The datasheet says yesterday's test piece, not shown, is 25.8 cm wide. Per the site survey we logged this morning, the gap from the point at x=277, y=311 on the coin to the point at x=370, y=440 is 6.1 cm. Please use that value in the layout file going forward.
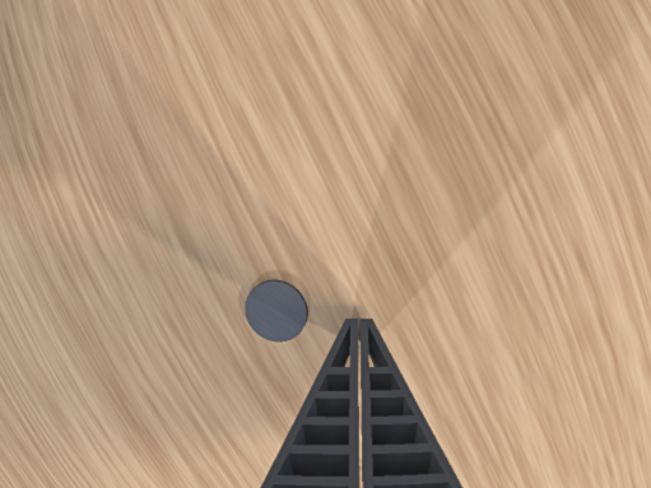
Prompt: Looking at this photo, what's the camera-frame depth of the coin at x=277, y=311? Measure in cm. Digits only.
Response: 15.7

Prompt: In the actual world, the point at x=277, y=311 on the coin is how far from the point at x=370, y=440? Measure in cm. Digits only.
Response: 6.1

